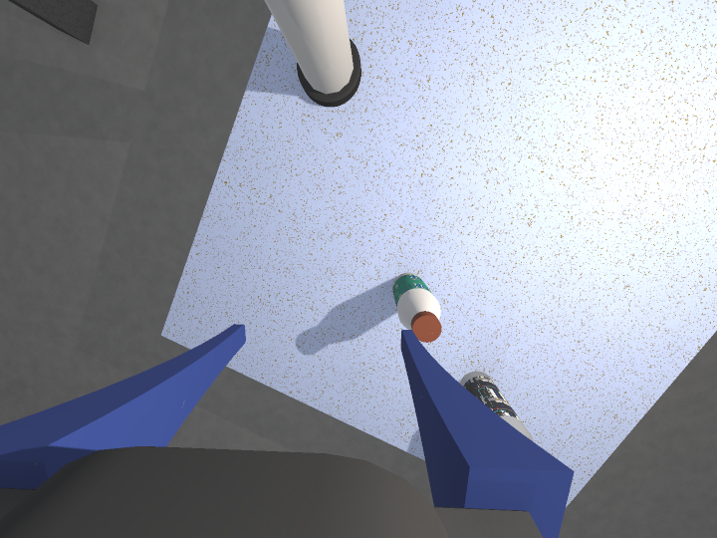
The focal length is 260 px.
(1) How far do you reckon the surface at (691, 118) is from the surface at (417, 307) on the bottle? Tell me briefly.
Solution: Somewhere around 0.472 m.
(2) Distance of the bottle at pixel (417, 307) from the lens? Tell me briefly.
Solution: That's 0.294 m.
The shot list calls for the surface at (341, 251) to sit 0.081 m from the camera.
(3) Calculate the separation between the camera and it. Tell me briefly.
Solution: The camera is 0.43 m from the surface at (341, 251).
